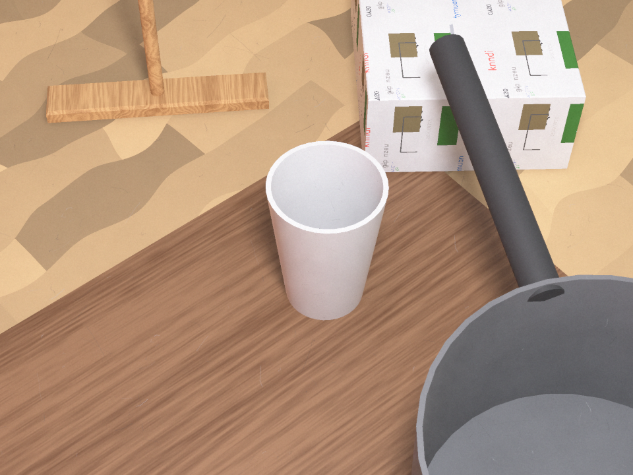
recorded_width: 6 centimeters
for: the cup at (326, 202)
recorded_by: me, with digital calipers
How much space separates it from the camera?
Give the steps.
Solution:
True span = 6.0 cm (from the question)
Edges: (275, 240), (381, 219)
Span in the image = sqrt((381 - 275)^2 + (240 - 219)^2) = 108 px
Focal length: about 1170 px
Distance from the camera = focal length * true span / span in the image = 1170 * 6.0 / 108 = 65.0 cm
